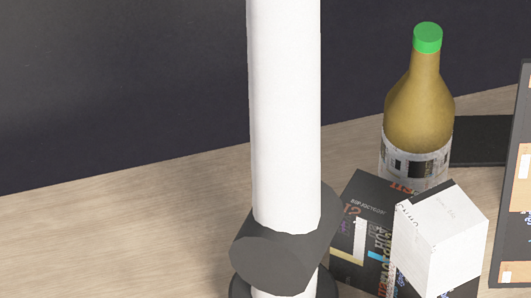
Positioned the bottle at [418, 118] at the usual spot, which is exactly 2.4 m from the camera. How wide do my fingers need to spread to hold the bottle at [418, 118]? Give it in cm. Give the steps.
Depth = 240.0 cm (from the question)
Opposite edges: (384, 102), (454, 110)
Span in the image = √((454 − 384)² + (110 − 102)²) = 70 px
Focal length ≈ 2490 px
Physical span = depth × span in the image / focal length = 240.0 × 70 / 2490 = 6.7 cm
